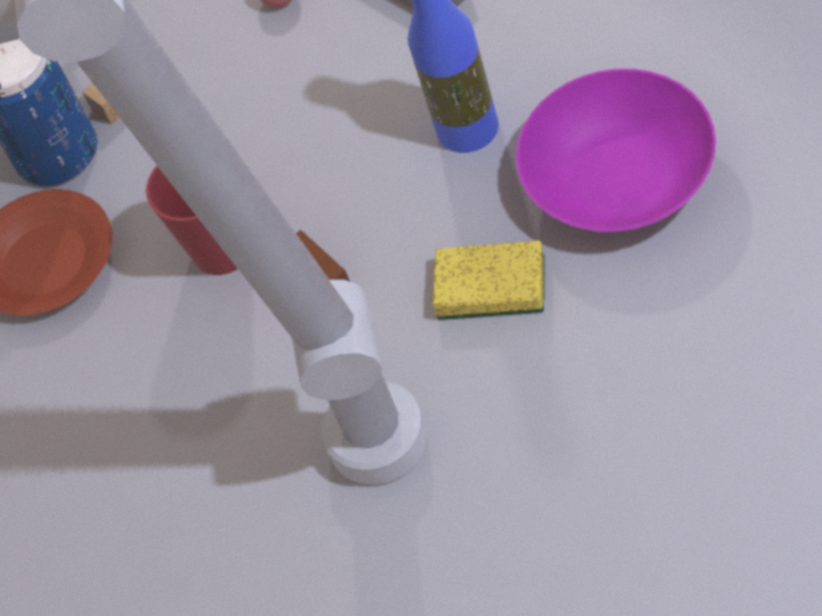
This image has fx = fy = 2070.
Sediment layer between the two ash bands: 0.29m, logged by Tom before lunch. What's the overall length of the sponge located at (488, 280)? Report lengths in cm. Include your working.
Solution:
Depth: about 181.8 cm
Opposite edges: (434, 284), (542, 276)
Span in the image = sqrt((542 - 434)^2 + (284 - 276)^2) = 108 px
Actual span = depth * span in the image / focal length = 181.8 * 108 / 2070 = 9.5 cm
